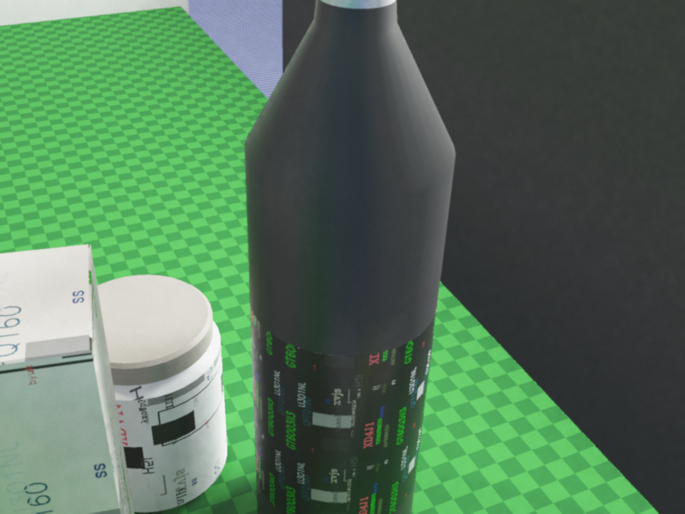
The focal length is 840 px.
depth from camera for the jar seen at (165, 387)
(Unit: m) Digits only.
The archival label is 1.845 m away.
0.425

